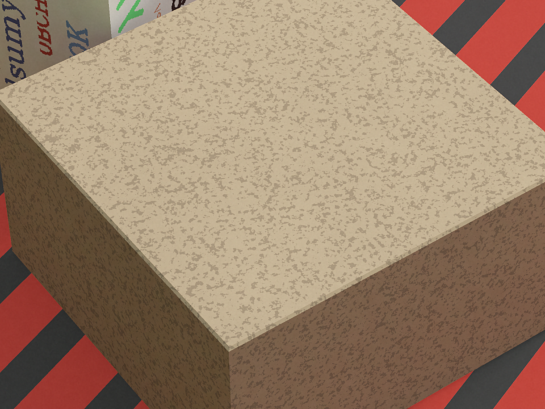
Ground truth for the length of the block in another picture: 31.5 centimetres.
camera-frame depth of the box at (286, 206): 65 centimetres
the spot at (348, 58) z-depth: 69.6 centimetres
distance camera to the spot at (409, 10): 82.3 centimetres
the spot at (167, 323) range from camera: 64.3 centimetres
